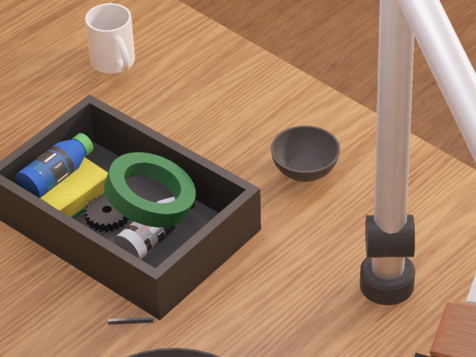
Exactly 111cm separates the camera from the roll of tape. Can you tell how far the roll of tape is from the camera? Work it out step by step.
Depth = 111.0 cm (given)
So the depth is 111.0 cm.
